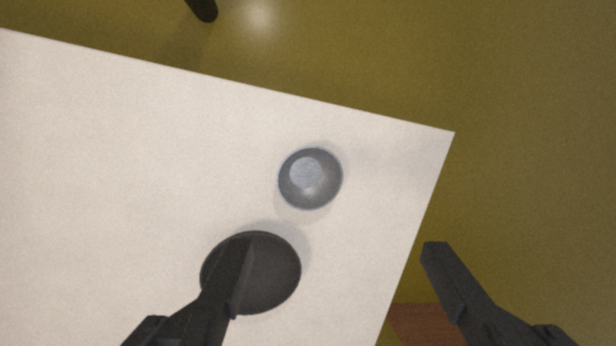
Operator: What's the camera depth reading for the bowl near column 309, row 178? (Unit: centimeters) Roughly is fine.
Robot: 35
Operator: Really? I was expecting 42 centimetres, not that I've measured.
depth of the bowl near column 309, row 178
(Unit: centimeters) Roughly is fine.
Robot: 35
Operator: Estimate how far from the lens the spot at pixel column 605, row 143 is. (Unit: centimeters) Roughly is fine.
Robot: 157
